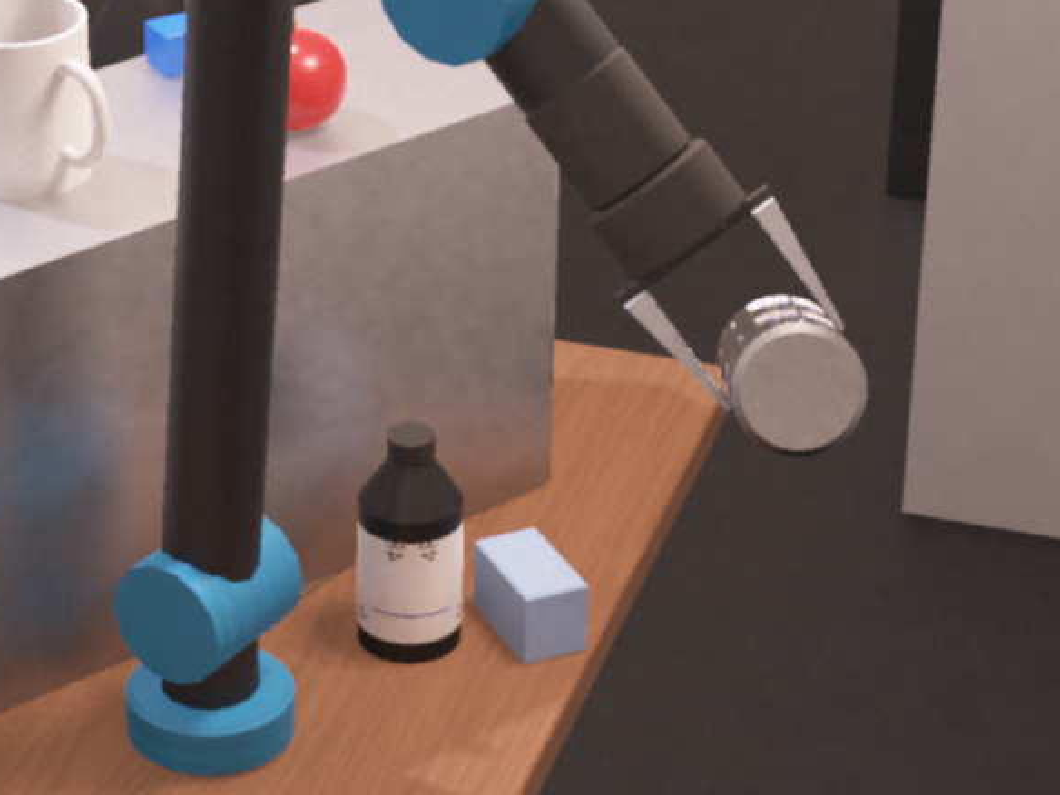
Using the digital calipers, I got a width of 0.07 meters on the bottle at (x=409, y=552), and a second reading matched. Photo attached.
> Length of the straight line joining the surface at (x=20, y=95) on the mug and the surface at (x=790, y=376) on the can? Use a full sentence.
The surface at (x=20, y=95) on the mug and the surface at (x=790, y=376) on the can are 0.63 meters apart.
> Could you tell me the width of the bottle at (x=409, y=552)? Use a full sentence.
The width of the bottle at (x=409, y=552) is 0.07 meters.
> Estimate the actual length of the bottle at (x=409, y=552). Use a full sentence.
The overall length of the bottle at (x=409, y=552) works out to 0.17 meters.
